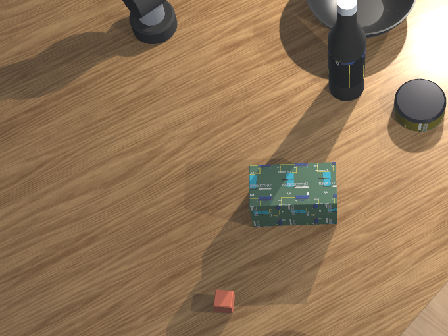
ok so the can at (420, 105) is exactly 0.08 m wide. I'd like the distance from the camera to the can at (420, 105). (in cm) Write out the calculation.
Physical size = 8.0 cm (your figure)
Opposite edges: (394, 105), (445, 105)
Apparent size = 445 - 394 = 51 px
Focal length ≈ 980 px
Depth = focal length × physical size / apparent size = 980 × 8.0 / 51 = 153.7 cm
